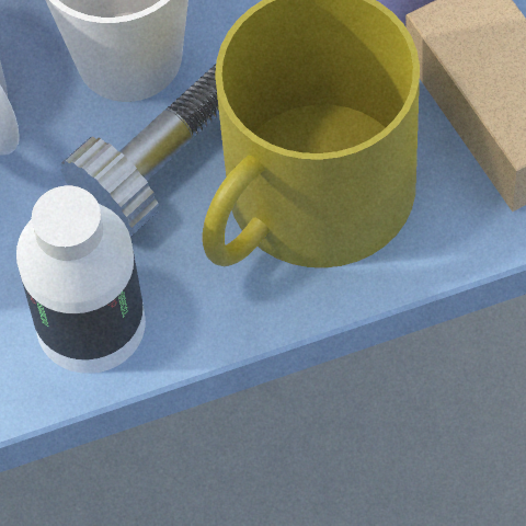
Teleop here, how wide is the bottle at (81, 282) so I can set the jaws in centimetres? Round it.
5 centimeters
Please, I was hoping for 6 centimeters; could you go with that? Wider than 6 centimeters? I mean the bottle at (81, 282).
no
